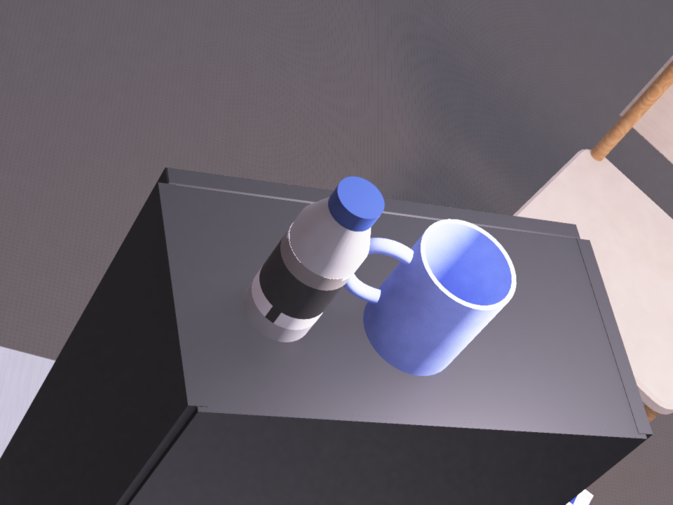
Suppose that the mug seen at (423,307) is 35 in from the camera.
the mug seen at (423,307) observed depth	35 in
